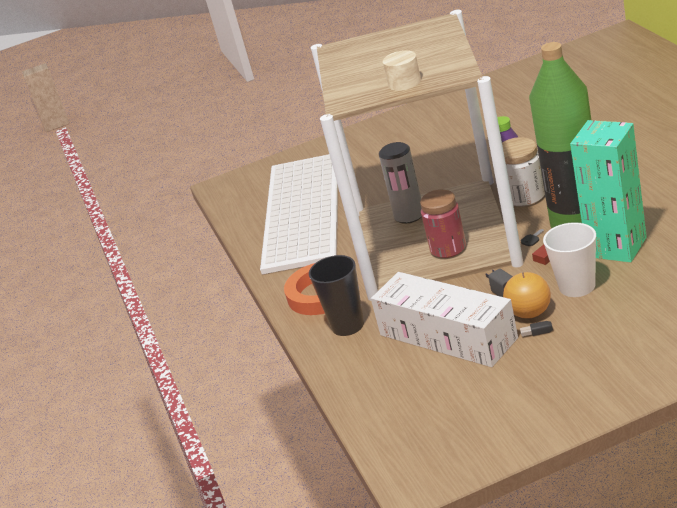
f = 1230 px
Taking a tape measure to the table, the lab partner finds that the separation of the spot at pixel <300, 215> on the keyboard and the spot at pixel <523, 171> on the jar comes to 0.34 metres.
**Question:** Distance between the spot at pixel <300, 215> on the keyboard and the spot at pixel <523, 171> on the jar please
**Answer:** 0.34 metres.

